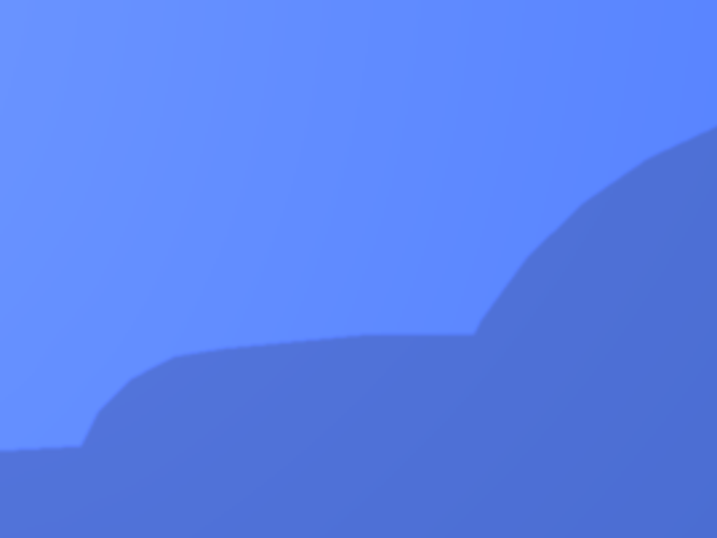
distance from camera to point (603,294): 17.1 centimeters
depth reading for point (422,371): 17 centimeters
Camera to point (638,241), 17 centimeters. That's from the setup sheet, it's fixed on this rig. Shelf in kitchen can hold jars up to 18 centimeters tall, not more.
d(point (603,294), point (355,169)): 3.5 centimeters
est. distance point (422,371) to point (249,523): 2.9 centimeters
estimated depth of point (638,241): 17 centimeters
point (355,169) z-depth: 16.6 centimeters
